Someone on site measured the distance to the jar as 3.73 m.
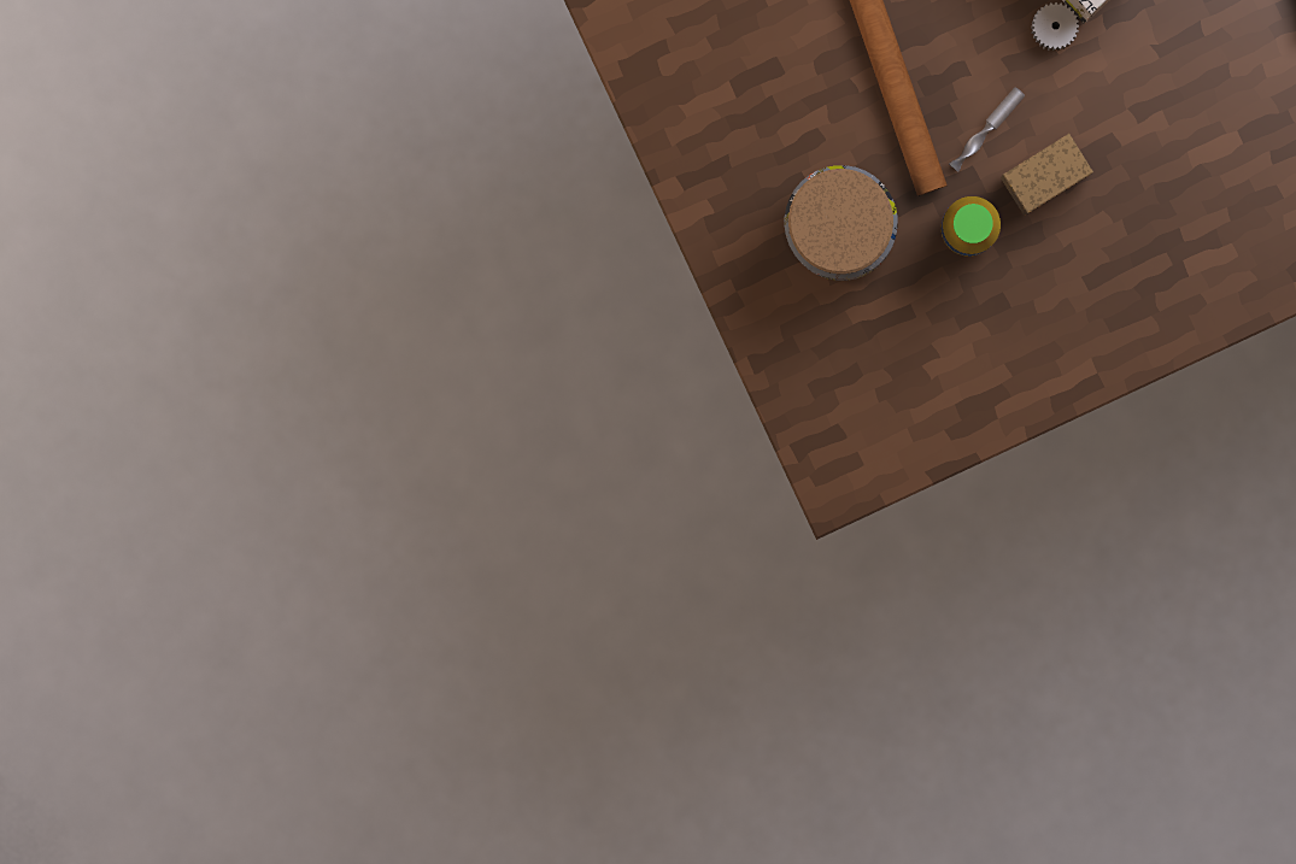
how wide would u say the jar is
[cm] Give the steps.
Distance ≈ 373.0 cm (as stated)
Edges: (785, 222), (897, 222)
Size in pixels = 897 - 785 = 112 px
Focal length ≈ 3590 px
Real size = distance · size in pixels / focal length = 373.0 · 112 / 3590 = 11.6 cm
